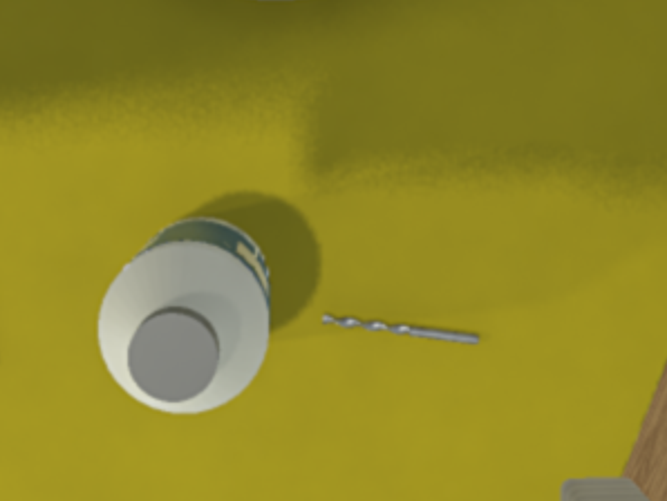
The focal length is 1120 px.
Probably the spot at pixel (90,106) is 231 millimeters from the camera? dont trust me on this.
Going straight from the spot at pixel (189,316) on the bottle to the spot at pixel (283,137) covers 166 millimeters.
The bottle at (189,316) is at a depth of 369 millimeters.
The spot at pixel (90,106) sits 509 millimeters from the camera.
